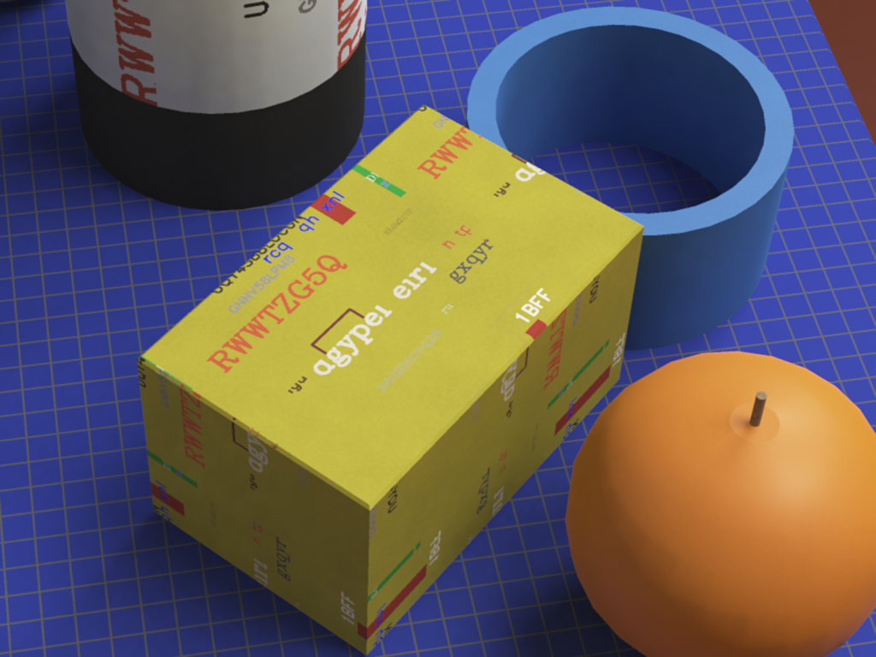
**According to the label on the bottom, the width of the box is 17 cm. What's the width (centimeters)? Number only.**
17

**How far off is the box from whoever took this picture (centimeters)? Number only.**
65.4

